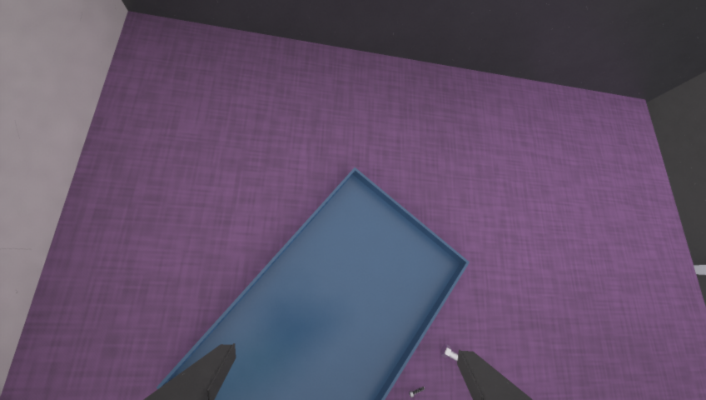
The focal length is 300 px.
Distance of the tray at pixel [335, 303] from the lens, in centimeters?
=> Approx. 34.8 cm
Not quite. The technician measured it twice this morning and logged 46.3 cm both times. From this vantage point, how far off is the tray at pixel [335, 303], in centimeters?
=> 46.3 cm
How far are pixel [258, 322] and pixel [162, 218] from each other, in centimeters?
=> Approx. 21.7 cm
